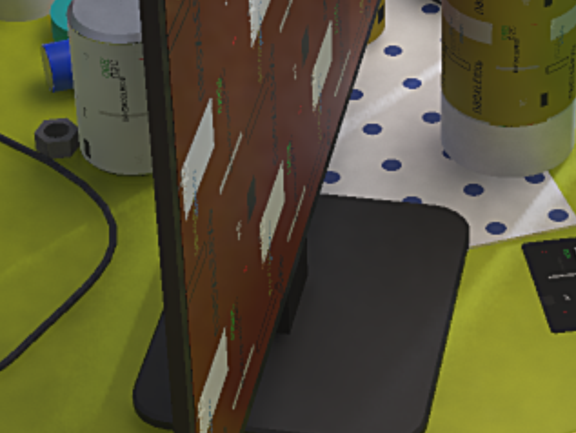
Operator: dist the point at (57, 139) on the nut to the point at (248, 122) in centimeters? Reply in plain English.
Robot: I'd say 41.3 cm.
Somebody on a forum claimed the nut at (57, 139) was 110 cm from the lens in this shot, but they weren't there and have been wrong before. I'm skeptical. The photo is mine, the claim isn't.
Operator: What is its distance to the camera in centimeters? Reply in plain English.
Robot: Approximately 156.8 cm.
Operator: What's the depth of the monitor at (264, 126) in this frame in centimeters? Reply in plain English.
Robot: Its depth is about 121.8 cm.
